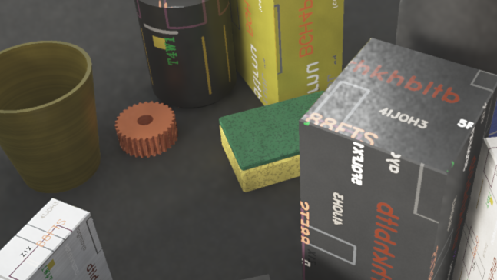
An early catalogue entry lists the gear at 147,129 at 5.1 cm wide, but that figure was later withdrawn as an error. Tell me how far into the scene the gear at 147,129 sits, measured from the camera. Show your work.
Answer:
Physical span ≈ 4.9 cm
Endpoints: (117, 136), (175, 122)
Apparent span = √((175 − 117)² + (136 − 122)²) = 60 px
Focal length ≈ 650 px
Depth = focal length × physical span / apparent span = 650 × 4.9 / 60 = 53.1 cm
